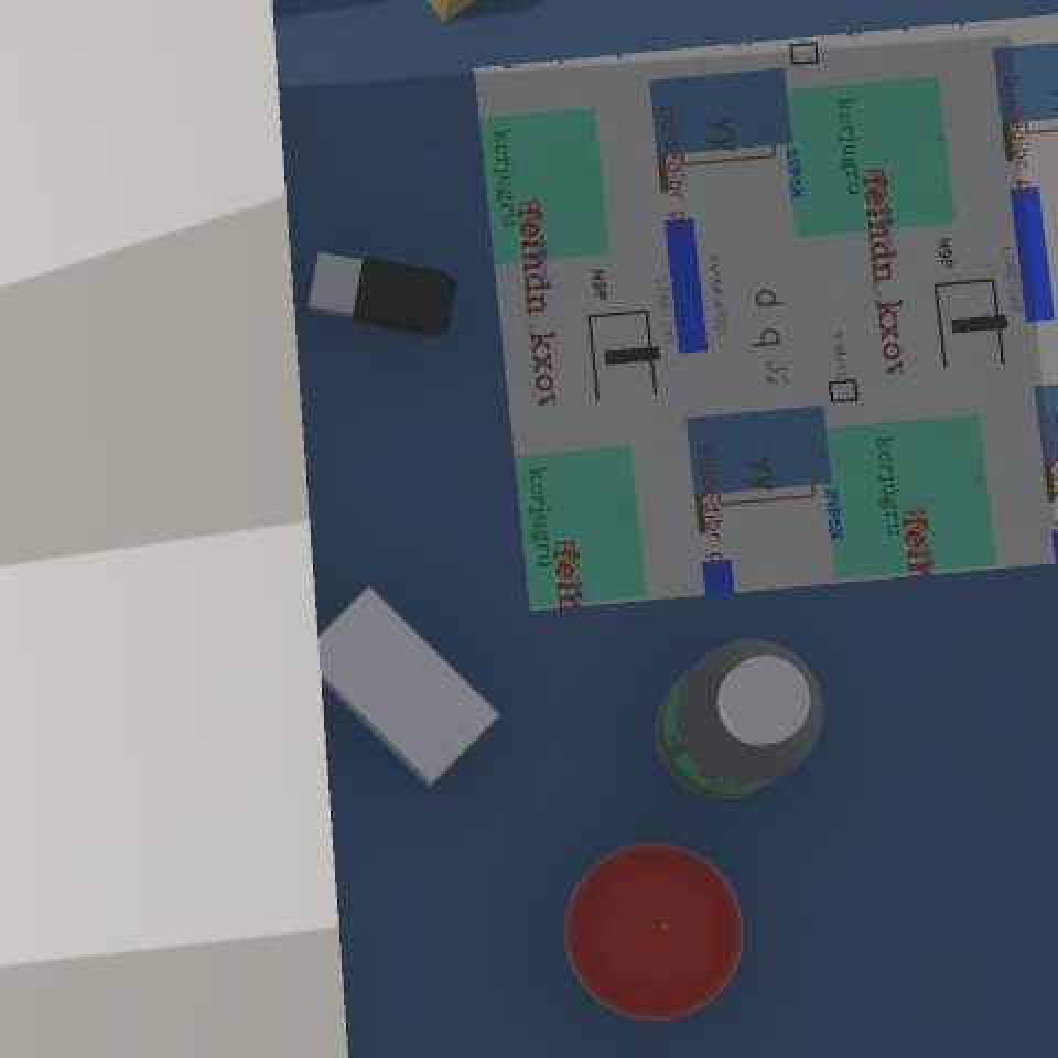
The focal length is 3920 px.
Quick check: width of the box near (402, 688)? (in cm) 4cm
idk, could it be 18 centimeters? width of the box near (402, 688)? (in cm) 4cm
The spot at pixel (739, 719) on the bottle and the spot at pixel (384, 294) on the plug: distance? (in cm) 23cm
